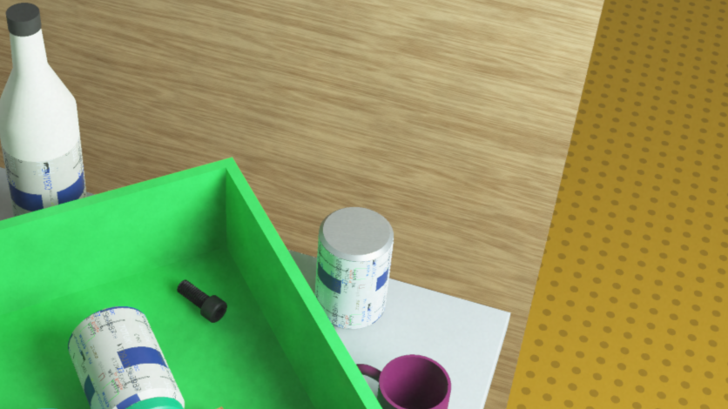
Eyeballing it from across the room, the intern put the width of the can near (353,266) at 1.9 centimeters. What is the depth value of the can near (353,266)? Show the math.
Real size ≈ 7.0 cm
Edge pixels: (317, 265), (388, 271)
Size in pixels = √((388 - 317)² + (271 - 265)²) = 71 px
Focal length ≈ 1210 px
Distance = focal length · real size / size in pixels = 1210 · 7.0 / 71 = 119.3 cm
